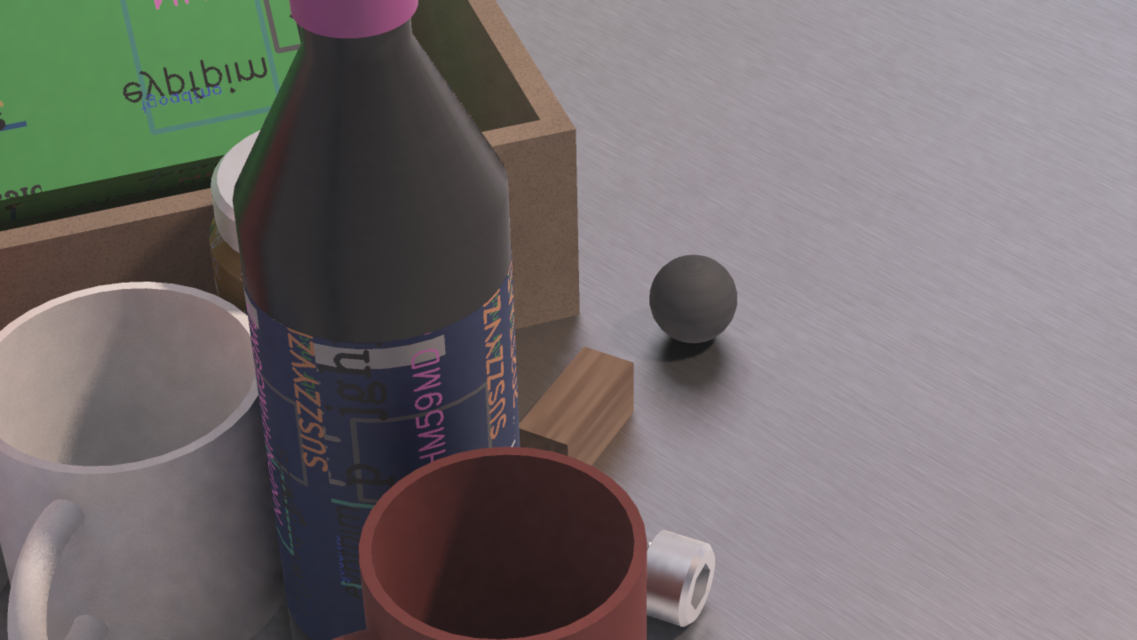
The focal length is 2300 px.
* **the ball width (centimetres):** 2.8
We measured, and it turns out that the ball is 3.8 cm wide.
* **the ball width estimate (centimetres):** 3.8
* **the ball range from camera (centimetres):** 99.6
